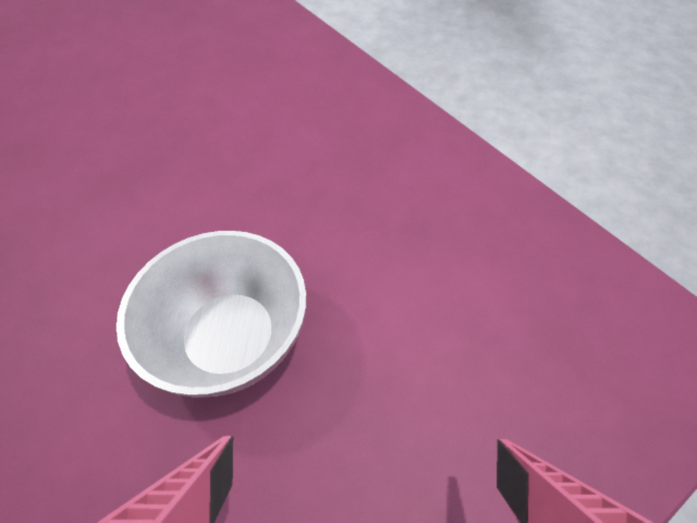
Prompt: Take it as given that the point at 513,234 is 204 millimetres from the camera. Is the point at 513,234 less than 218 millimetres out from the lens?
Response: yes

